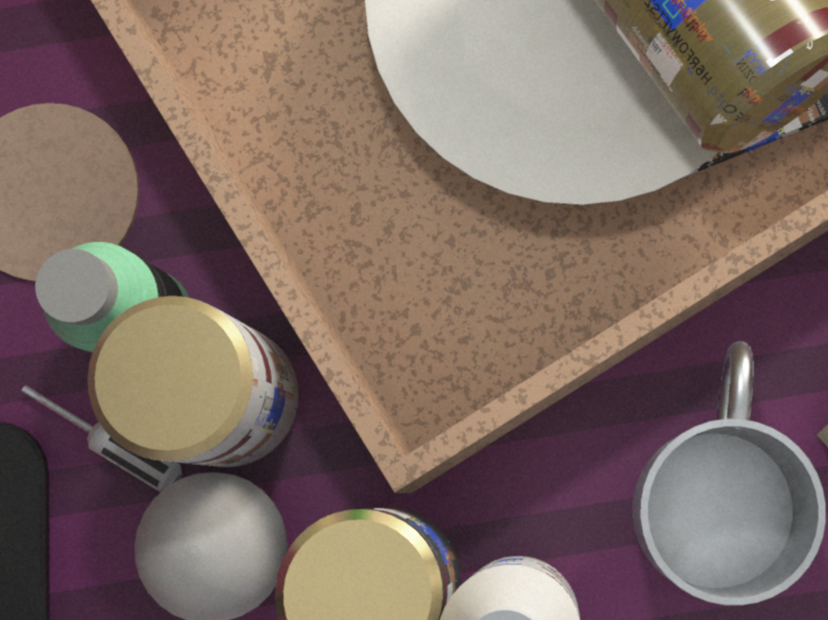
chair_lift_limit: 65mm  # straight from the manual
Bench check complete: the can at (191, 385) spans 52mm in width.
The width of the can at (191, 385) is 52mm.
